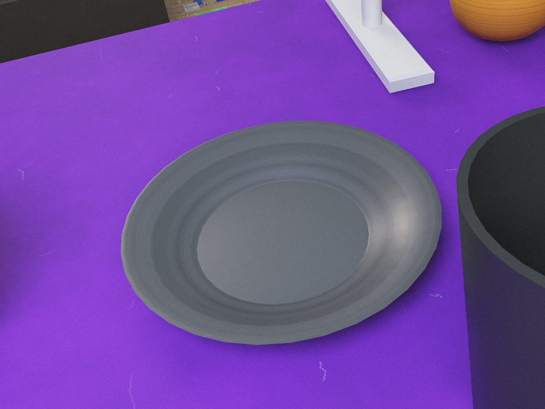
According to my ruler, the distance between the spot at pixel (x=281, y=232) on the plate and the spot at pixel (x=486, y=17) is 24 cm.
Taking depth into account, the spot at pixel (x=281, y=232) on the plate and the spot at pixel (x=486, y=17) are 24 cm apart.
